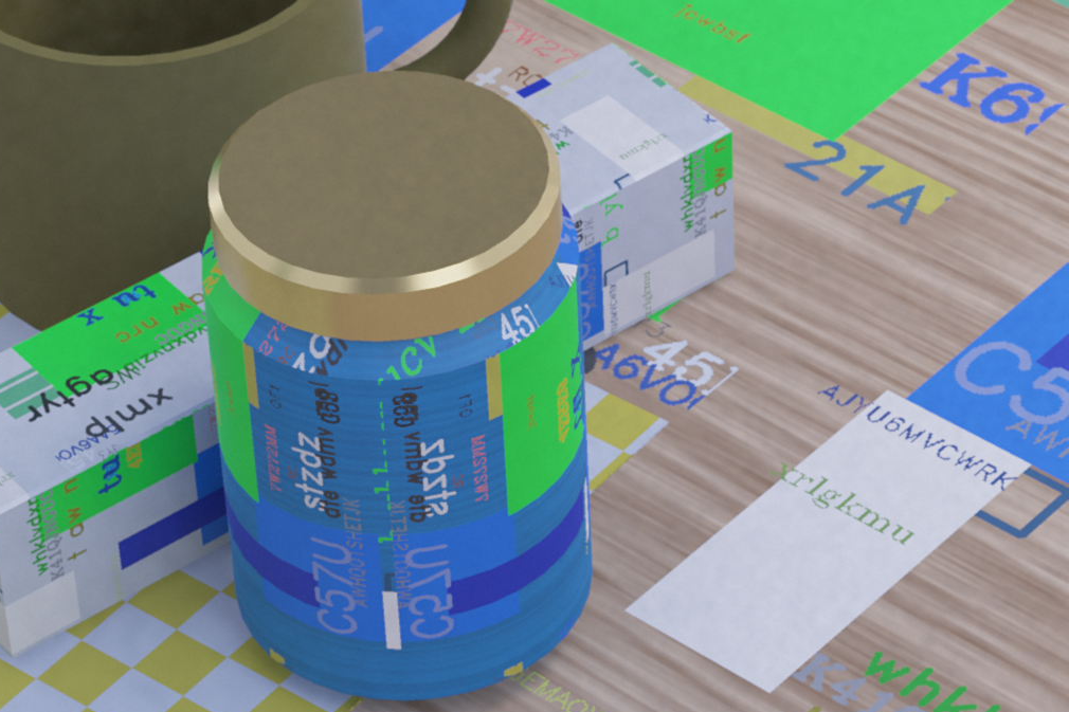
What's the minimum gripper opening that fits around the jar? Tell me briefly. Roughly 6.9 cm.
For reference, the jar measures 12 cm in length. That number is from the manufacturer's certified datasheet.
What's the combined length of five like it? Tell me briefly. It works out to 60 cm.
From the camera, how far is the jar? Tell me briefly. The camera is 88.5 cm from the jar.
